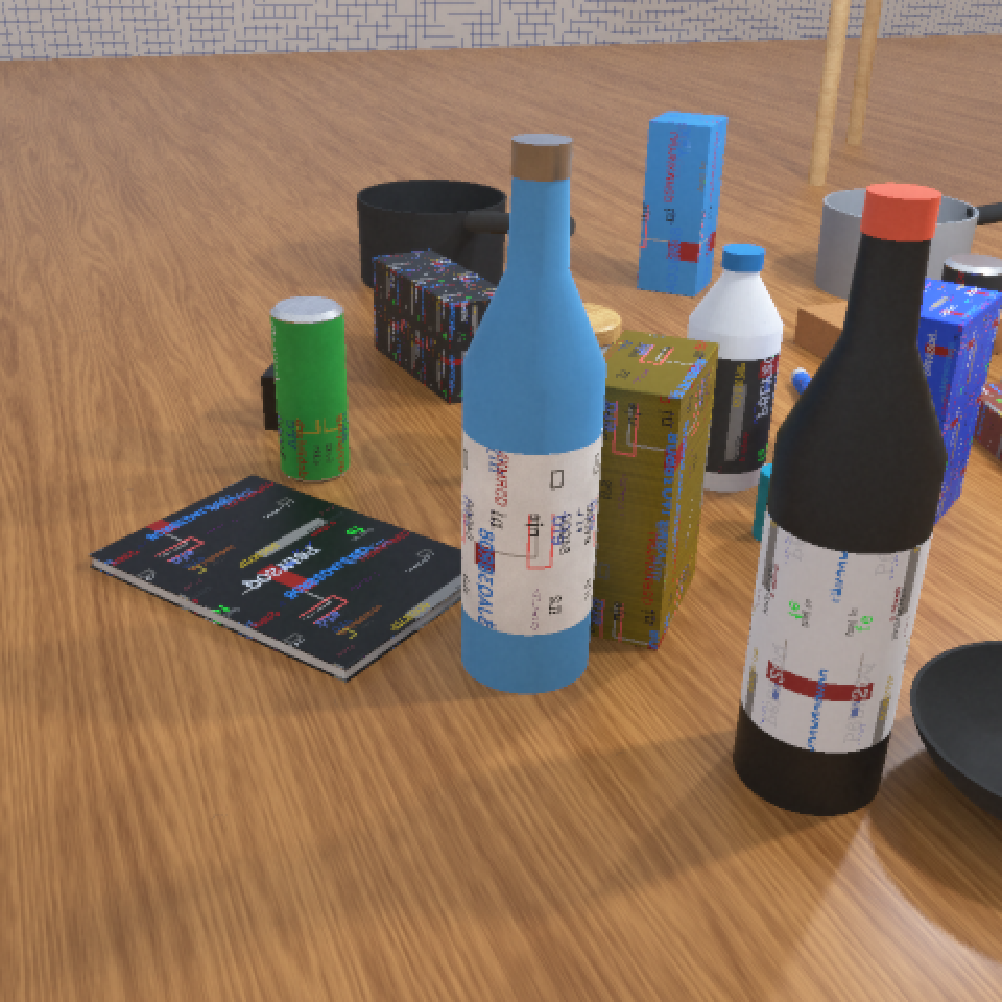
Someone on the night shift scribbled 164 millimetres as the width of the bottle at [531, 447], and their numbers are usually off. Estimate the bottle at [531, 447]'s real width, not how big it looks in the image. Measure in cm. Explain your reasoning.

Distance ≈ 62.9 cm
Edges: (464, 411), (602, 415)
Size in pixels = √((602 − 464)² + (415 − 411)²) = 138 px
Focal length ≈ 1210 px
Physical size = distance × size in pixels / focal length = 62.9 × 138 / 1210 = 7.2 cm
